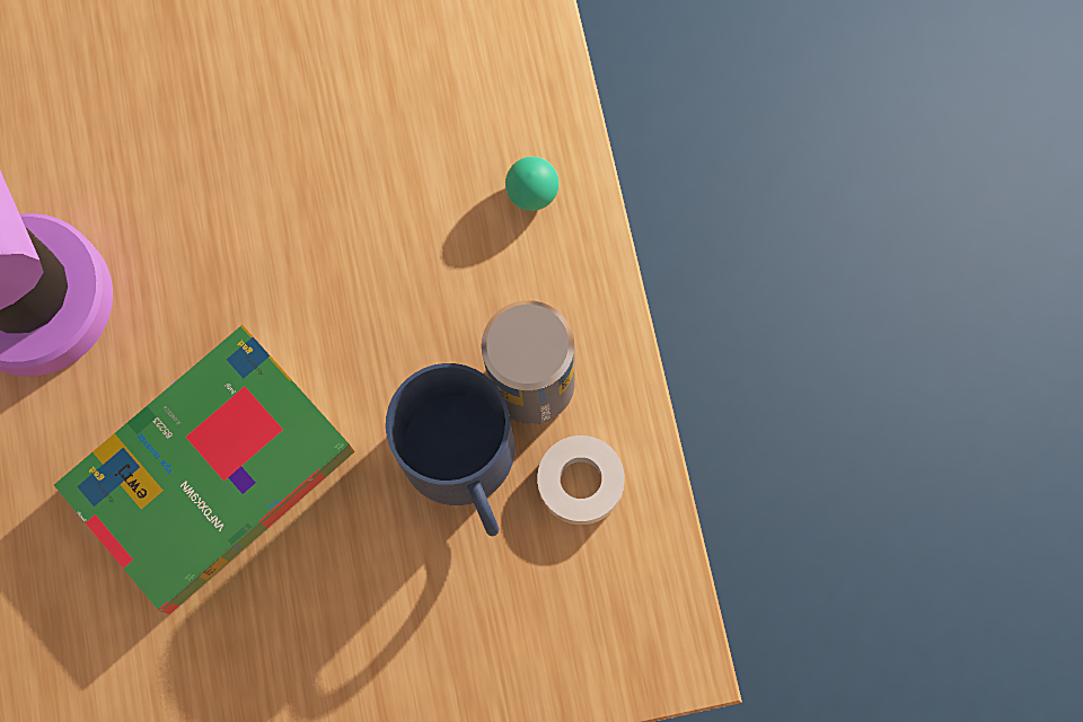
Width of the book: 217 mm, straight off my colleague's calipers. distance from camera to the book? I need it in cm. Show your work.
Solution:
Actual size ≈ 21.7 cm (as stated)
Opposite edges: (109, 551), (299, 388)
Apparent size = √((299 − 109)² + (551 − 388)²) = 250 px
Focal length ≈ 1570 px
Depth = focal length × actual size ÷ apparent size = 1570 × 21.7 ÷ 250 = 136.3 cm
